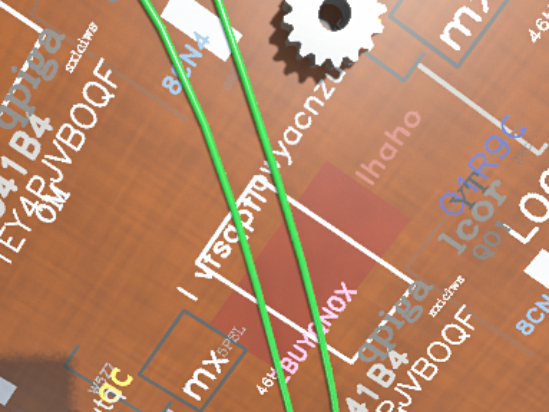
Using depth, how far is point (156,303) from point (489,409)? 17.4 cm
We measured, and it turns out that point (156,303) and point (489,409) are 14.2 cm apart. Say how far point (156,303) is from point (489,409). 14.2 cm
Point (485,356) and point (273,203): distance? 10.5 cm
